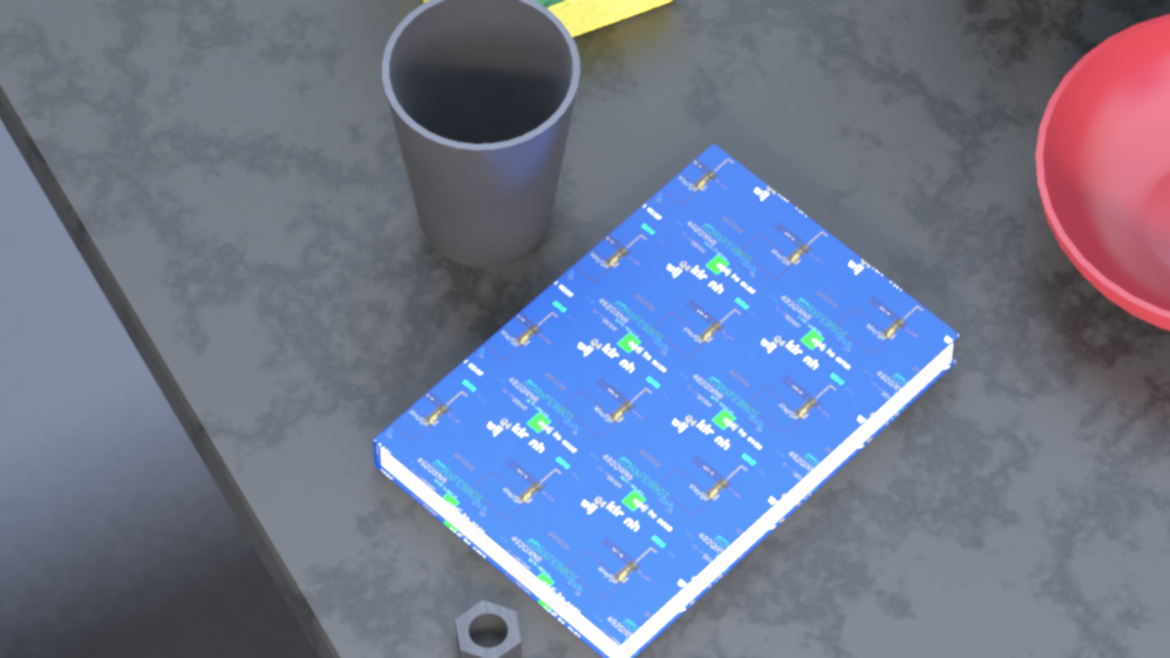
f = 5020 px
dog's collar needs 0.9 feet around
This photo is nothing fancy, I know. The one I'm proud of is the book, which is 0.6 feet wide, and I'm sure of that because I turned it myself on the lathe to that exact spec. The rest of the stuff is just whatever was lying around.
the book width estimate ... 0.6 feet
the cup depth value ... 9 feet
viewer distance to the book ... 8.7 feet
